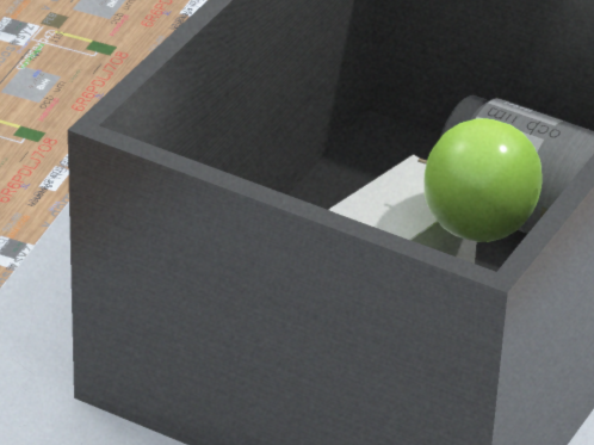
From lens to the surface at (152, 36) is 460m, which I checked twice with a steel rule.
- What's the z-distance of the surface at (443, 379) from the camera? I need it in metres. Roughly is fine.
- Its depth is about 1.7m.
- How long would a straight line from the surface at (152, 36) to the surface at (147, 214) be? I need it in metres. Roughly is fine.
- That's roughly 1.8m.
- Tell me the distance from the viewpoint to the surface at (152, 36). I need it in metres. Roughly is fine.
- About 3.5m, going by the photo. Is 460m a typo?
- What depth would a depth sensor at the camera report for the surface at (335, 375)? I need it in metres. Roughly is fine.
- Roughly 1.7m.
